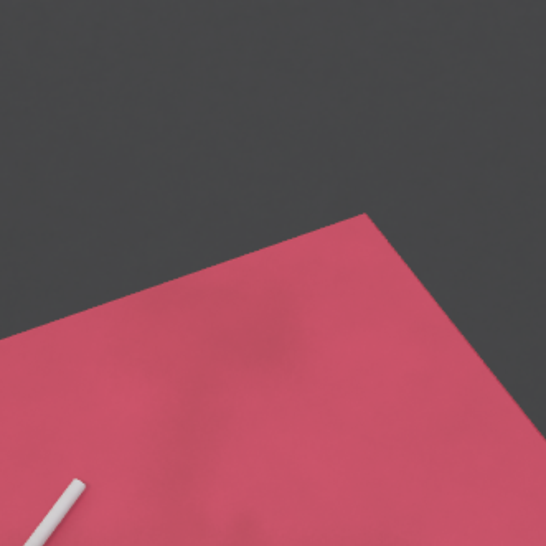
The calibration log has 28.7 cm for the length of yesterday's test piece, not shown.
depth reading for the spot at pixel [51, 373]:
35.9 cm
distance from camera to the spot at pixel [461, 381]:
34.2 cm
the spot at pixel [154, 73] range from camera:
222.8 cm
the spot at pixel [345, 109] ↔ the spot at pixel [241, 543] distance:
185 cm
